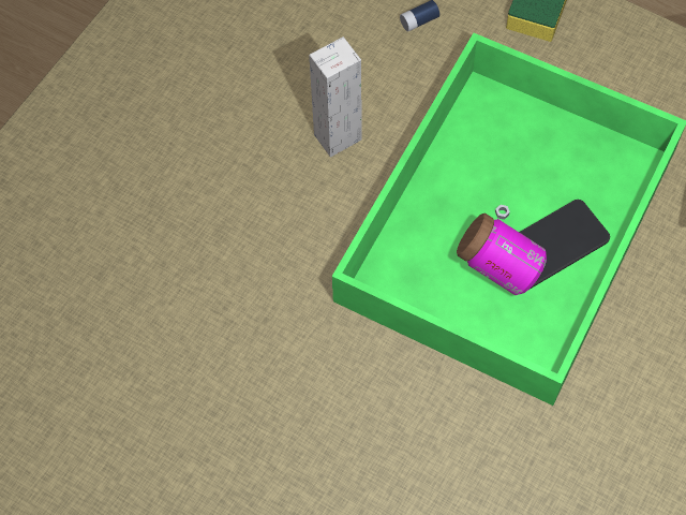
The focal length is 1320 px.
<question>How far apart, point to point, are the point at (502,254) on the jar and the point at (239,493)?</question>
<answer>Close to 0.42 meters.</answer>
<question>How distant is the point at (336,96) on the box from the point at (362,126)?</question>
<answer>Estimated: 0.15 meters.</answer>
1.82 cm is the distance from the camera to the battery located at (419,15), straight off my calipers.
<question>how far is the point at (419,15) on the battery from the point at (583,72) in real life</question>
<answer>Just about 0.24 meters.</answer>
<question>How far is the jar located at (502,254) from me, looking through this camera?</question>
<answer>About 1.59 meters from the camera.</answer>
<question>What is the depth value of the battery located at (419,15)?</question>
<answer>About 1.82 meters, going by the photo. Is 1.82 cm a typo?</answer>
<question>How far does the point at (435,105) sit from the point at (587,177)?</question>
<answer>Roughly 0.22 meters.</answer>
